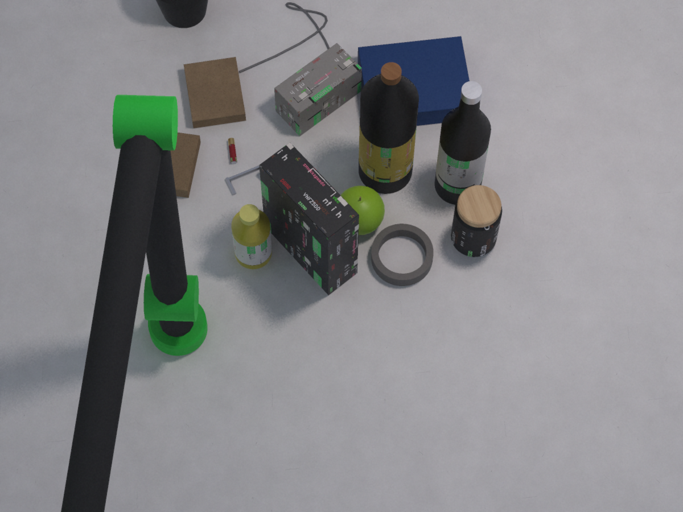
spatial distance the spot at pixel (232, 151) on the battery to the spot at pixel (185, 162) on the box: 0.08 meters
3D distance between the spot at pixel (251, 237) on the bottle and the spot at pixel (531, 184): 0.48 meters
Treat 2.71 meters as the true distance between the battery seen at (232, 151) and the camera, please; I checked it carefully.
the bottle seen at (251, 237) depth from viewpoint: 2.54 meters
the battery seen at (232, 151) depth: 2.71 meters
